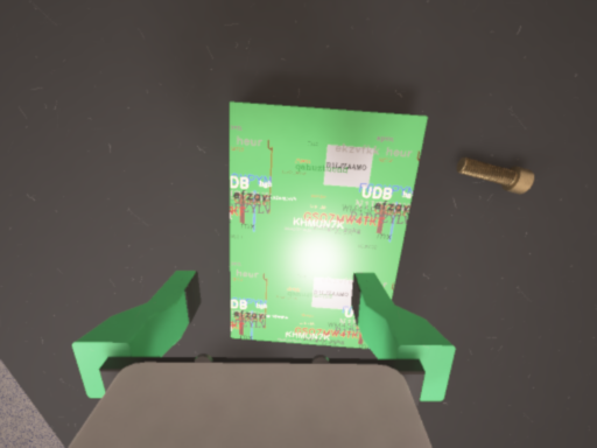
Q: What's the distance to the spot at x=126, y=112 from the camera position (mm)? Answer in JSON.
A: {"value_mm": 234}
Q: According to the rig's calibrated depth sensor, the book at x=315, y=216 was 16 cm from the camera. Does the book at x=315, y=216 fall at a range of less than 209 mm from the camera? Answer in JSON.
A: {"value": true}
